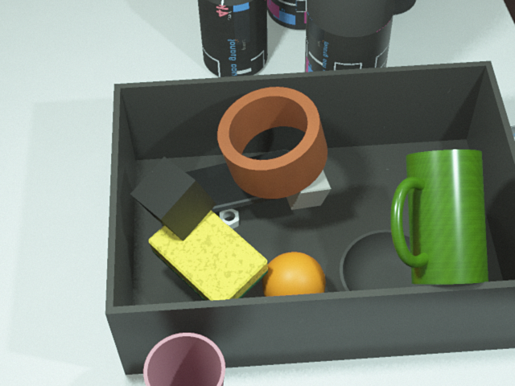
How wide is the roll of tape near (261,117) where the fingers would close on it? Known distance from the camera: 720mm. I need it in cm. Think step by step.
Depth = 72.0 cm, as given
Edge pixels: (224, 159), (321, 126)
Size in pixels = √((321 − 224)² + (159 − 126)²) = 102 px
Focal length ≈ 910 px
True size = depth × size in pixels / focal length = 72.0 × 102 / 910 = 8.1 cm
